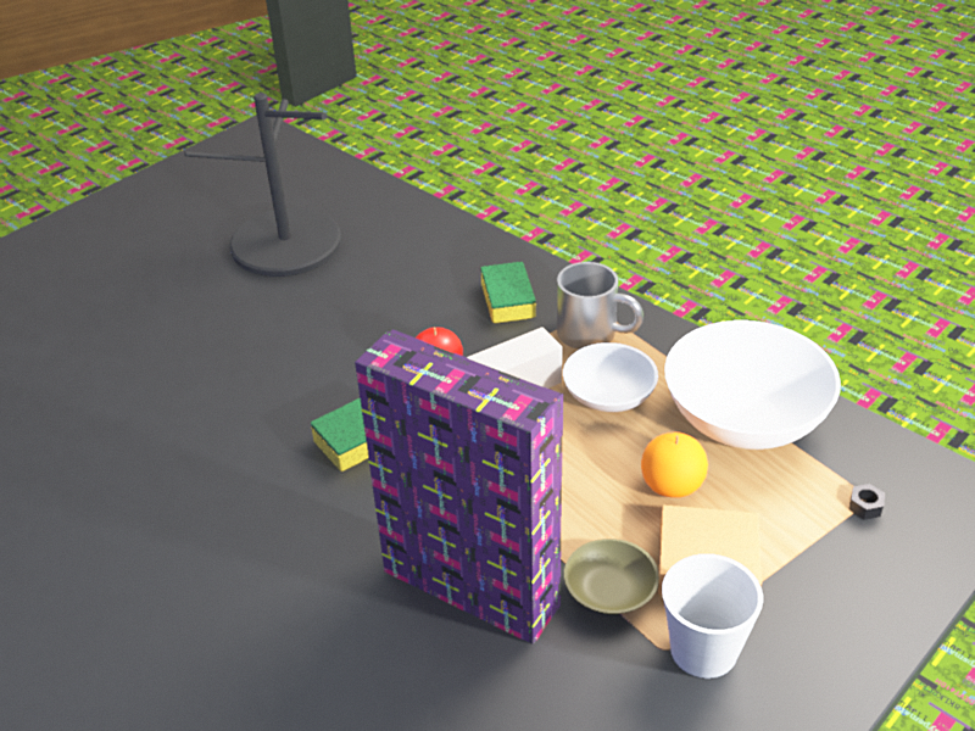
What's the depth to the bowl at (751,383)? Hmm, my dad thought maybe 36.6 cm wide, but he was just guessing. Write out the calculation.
Real span ≈ 18.4 cm
Opposite edges: (668, 385), (839, 385)
Apparent span = 839 - 668 = 171 px
Focal length ≈ 1160 px
Depth = focal length * real span / apparent span = 1160 * 18.4 / 171 = 124.8 cm
